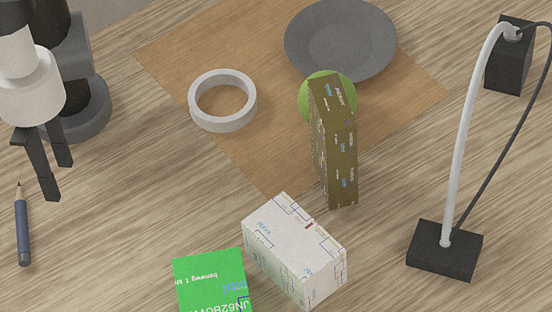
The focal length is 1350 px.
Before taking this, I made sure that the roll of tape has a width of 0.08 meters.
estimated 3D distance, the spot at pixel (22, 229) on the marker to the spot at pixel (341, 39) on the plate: 0.45 meters.
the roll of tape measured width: 0.08 meters.
